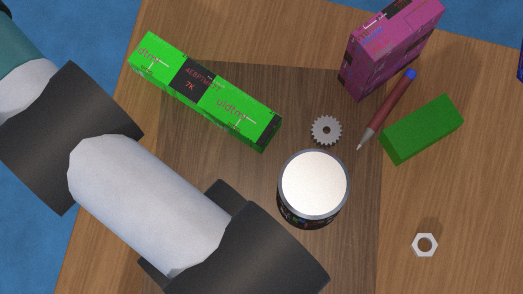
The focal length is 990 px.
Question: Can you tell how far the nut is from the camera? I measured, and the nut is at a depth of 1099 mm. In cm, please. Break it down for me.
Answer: Depth = 109.9 cm, as given
There's nothing to calculate: the depth is 109.9 cm.
